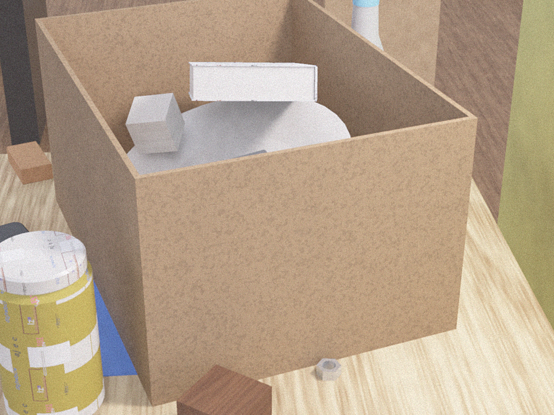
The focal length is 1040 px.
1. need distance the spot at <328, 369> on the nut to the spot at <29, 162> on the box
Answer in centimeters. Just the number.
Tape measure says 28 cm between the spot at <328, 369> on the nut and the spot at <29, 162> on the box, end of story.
28
